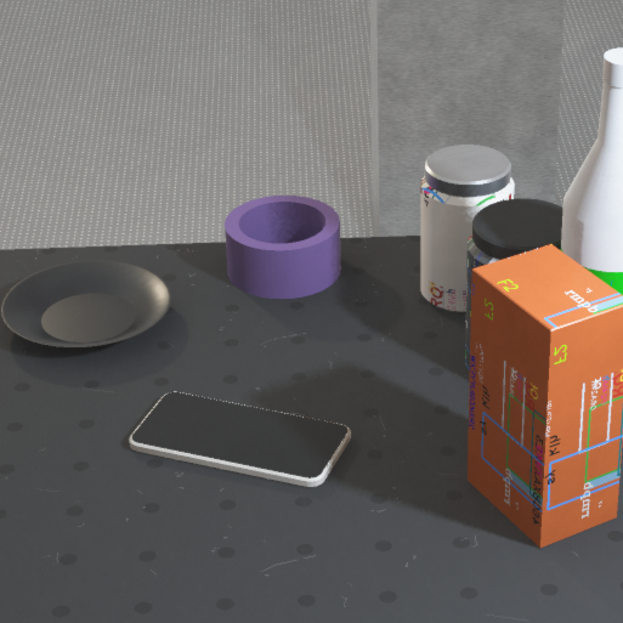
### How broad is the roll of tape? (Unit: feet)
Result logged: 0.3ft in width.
0.3ft

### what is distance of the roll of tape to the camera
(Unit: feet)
4.8ft

